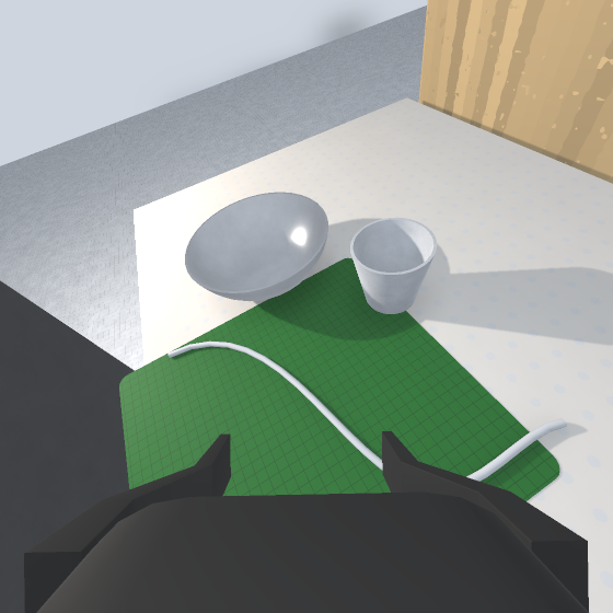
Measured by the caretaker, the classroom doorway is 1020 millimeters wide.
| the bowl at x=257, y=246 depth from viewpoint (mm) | 460 |
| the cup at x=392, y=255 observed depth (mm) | 357 |
